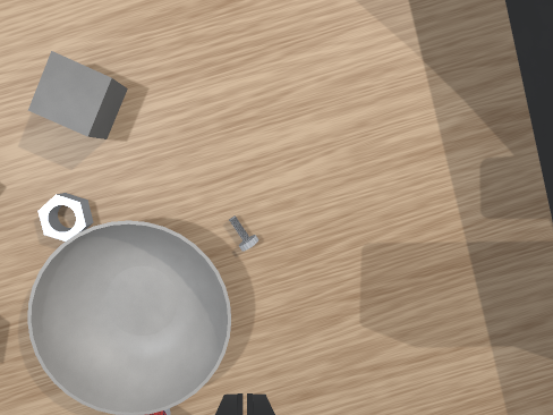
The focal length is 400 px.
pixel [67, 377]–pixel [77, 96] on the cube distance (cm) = 24.2
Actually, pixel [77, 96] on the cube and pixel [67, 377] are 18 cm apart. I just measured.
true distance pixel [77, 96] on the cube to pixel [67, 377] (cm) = 18
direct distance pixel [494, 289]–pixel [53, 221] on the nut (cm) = 32.3
